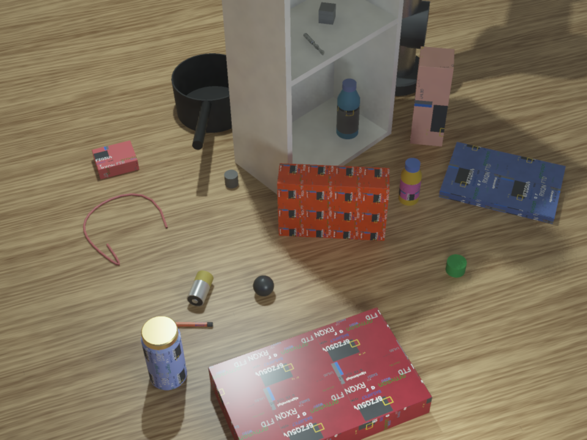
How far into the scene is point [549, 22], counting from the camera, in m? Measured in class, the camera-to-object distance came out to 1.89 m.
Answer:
1.89 m
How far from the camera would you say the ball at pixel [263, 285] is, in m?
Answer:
1.37 m
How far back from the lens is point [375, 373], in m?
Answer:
1.24 m
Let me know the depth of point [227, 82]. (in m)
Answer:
1.74 m
